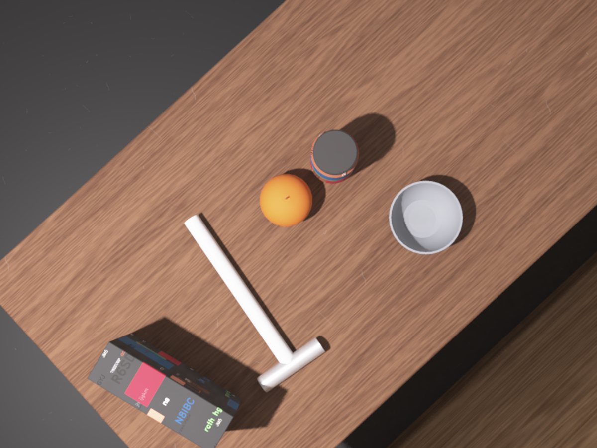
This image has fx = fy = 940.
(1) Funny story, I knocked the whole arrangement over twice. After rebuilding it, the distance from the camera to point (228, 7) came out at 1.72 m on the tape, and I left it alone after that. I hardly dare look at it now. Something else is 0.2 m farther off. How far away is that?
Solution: 1.92 m
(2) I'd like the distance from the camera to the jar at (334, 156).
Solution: 0.99 m
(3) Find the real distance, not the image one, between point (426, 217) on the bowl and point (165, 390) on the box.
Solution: 0.36 m
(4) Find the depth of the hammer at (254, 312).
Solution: 1.06 m
